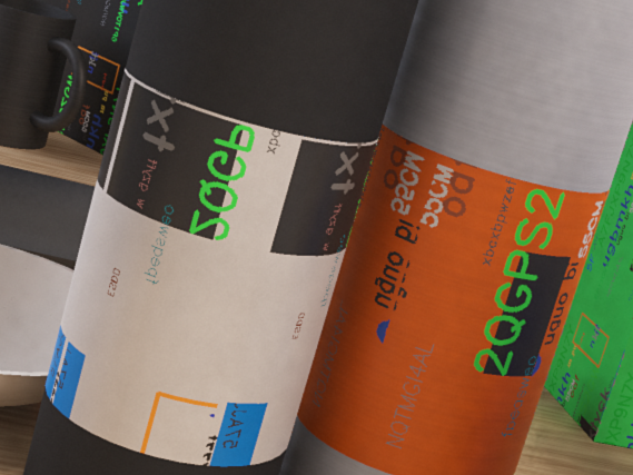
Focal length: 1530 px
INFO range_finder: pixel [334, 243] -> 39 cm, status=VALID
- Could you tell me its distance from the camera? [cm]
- Depth: 39 cm.
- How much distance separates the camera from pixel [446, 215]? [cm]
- 40.1 cm from the camera.
